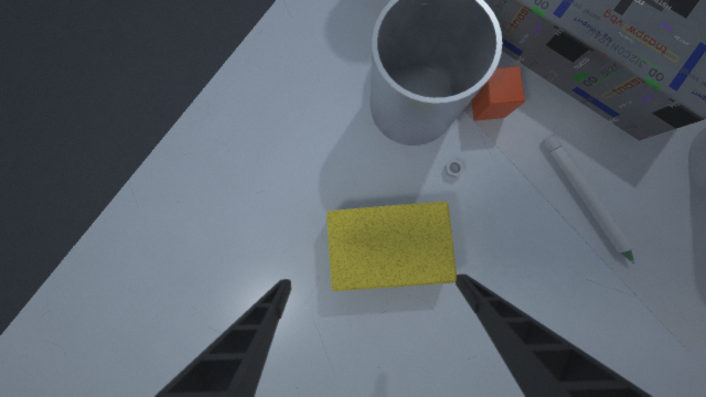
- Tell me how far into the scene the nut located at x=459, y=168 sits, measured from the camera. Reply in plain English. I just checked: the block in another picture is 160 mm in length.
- 231 mm, roughly.
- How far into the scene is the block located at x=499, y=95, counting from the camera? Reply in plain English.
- About 206 mm from the camera.
